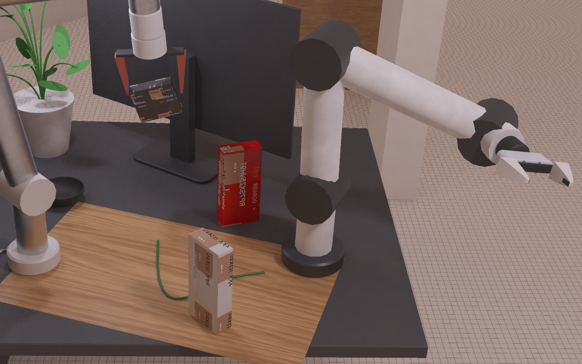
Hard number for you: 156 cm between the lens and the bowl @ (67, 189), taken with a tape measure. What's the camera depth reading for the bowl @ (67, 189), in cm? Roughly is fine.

156 cm

